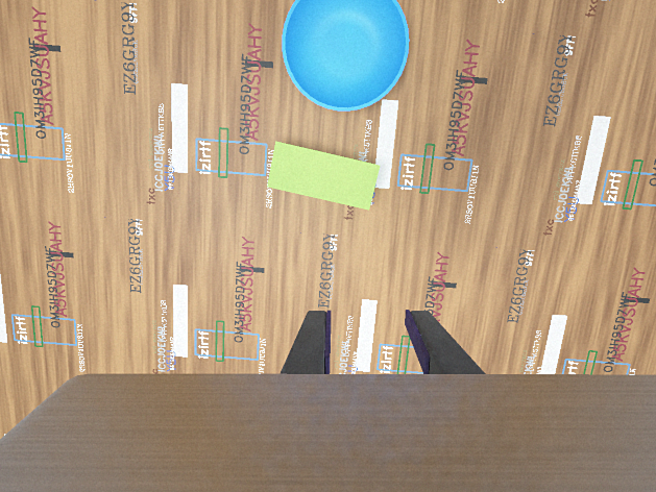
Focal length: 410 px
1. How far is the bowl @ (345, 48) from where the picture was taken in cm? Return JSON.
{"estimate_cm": 38.1}
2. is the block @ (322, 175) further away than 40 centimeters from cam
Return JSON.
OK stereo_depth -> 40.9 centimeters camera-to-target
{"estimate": true}
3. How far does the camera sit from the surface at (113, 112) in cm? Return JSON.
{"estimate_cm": 43.4}
